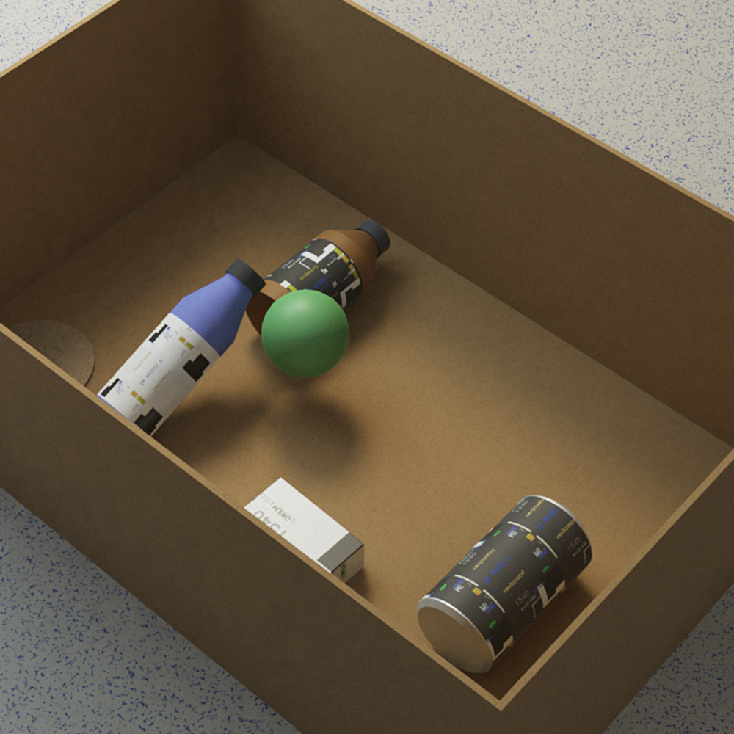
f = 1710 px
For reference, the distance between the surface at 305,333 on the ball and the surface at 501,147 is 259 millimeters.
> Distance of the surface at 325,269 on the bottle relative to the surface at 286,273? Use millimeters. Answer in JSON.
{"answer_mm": 39}
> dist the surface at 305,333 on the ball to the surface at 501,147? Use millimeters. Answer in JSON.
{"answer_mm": 259}
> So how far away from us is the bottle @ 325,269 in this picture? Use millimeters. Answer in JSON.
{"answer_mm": 1708}
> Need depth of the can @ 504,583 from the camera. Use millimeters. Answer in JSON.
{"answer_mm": 1463}
